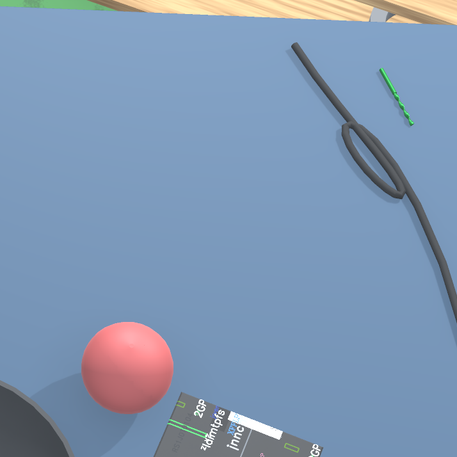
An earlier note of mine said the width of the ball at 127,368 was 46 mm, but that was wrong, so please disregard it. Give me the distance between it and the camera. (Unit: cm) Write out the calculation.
Real span ≈ 5.6 cm
Edge pixels: (81, 368), (173, 368)
Span in pixels = 173 − 81 = 92 px
Focal length ≈ 1950 px
Distance from the camera = focal length × real span ÷ span in pixels = 1950 × 5.6 ÷ 92 = 118.7 cm
